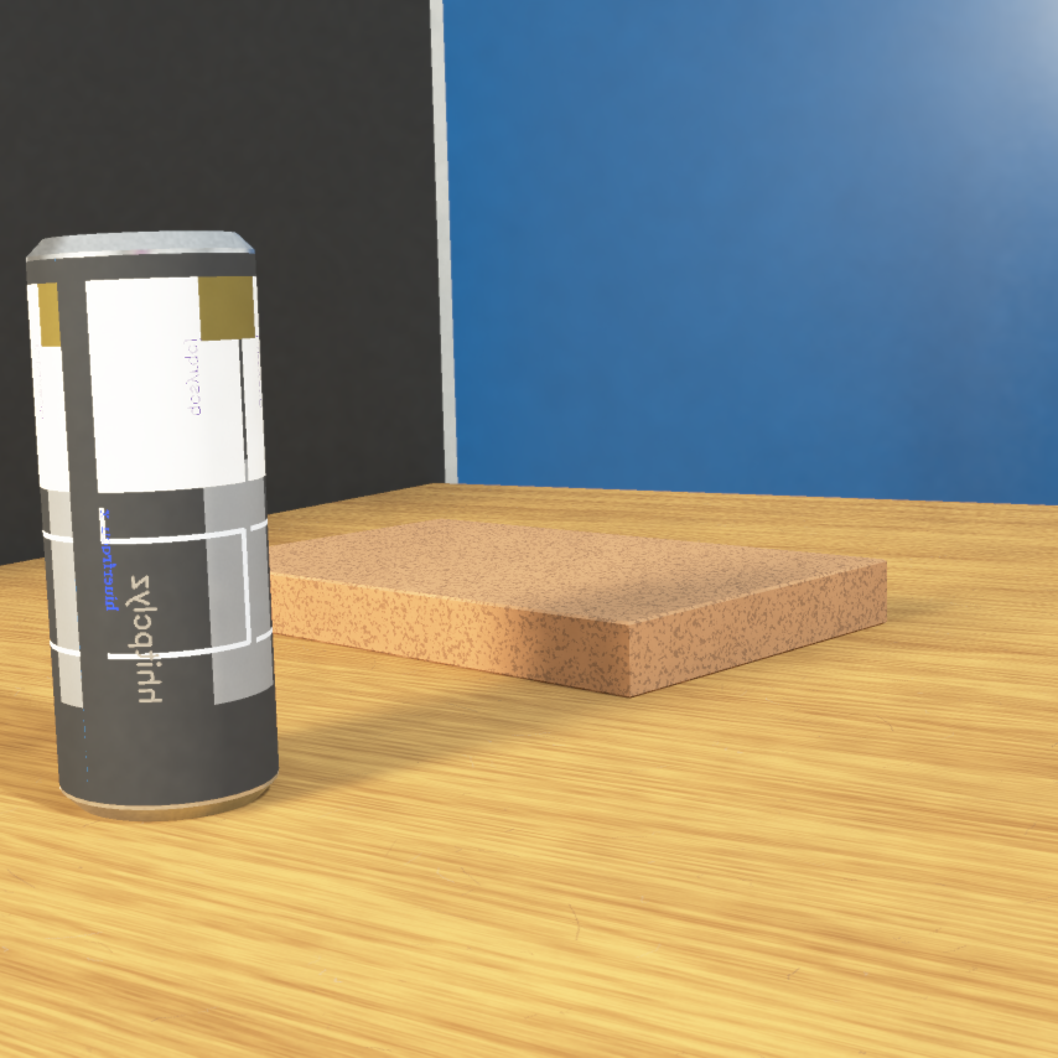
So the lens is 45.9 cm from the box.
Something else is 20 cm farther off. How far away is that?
65.9 cm
